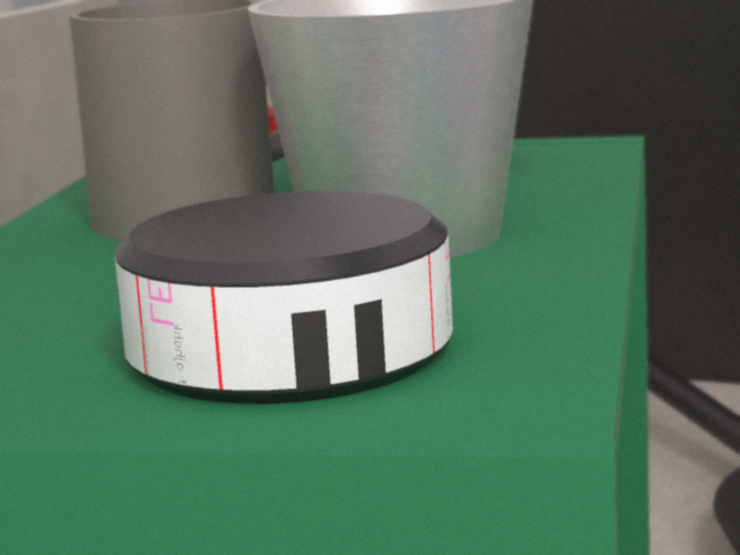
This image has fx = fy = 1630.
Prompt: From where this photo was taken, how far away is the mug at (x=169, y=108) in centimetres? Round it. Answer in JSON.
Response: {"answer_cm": 54}

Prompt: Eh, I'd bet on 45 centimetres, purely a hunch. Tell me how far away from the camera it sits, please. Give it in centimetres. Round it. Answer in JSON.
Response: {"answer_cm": 54}

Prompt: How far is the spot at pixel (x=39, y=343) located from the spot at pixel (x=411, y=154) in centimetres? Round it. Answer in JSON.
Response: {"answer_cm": 13}

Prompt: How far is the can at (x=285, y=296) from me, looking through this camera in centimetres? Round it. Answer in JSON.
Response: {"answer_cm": 38}

